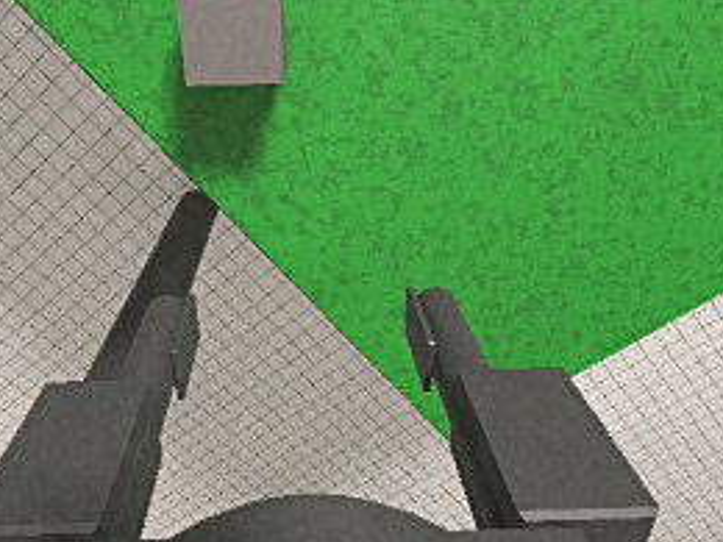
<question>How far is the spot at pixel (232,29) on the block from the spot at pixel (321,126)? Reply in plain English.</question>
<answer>Somewhere around 7.6 cm.</answer>
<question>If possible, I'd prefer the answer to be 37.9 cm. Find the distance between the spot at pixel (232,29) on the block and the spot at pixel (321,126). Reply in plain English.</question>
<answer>~7.6 cm</answer>
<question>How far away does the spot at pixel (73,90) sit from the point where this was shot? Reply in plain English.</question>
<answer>About 107.6 cm.</answer>
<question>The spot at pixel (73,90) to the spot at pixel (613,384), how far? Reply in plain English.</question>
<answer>About 148.3 cm, straight-line.</answer>
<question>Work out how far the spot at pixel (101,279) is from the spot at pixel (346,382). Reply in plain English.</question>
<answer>~67.1 cm</answer>
